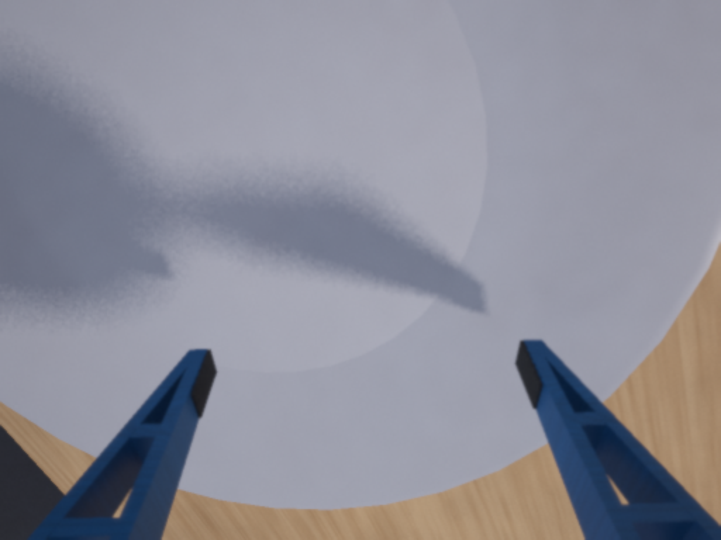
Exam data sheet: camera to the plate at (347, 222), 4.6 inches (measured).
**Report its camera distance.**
4.6 inches

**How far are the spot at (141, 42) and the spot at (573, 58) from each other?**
3.6 inches

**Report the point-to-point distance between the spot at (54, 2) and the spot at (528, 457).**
7 inches

